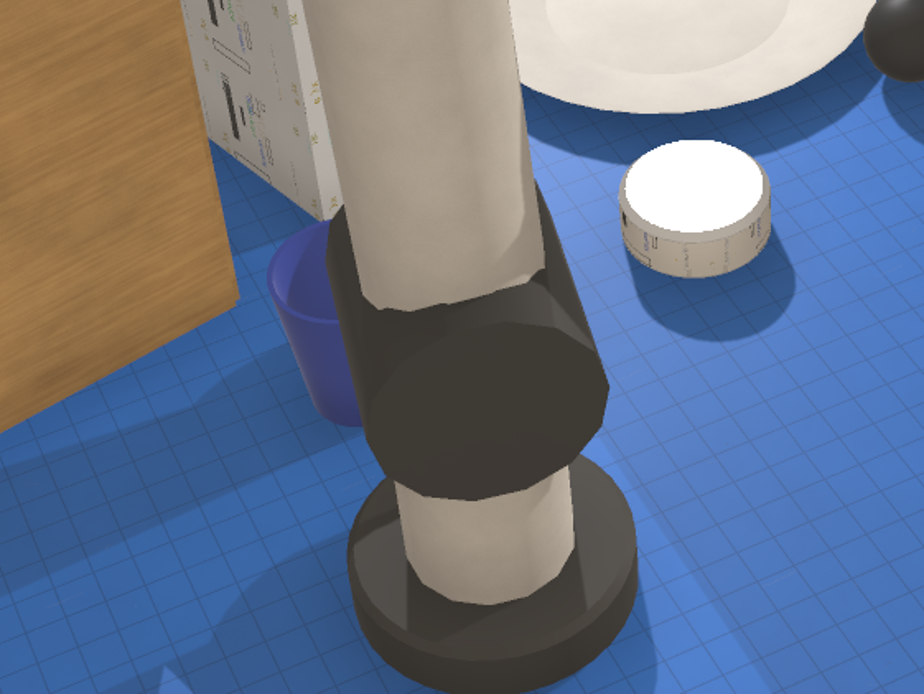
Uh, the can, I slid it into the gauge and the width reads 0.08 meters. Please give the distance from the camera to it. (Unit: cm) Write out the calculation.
Actual span ≈ 8.0 cm (given)
Endpoints: (620, 209), (770, 209)
Apparent span = 770 − 620 = 150 px
Focal length ≈ 2560 px
Distance = focal length × actual span / apparent span = 2560 × 8.0 / 150 = 136.5 cm
